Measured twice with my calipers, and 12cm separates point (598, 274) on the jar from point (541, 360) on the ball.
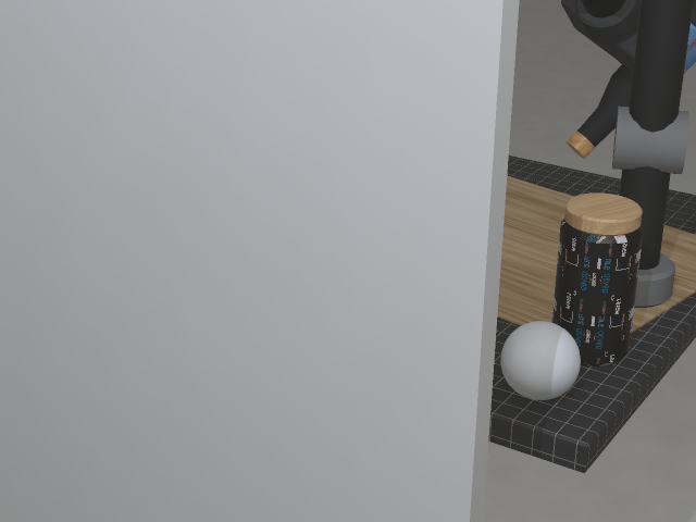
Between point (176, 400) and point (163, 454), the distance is 6.3cm.
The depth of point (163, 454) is 111.3cm.
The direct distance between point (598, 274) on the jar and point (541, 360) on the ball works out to 12cm.
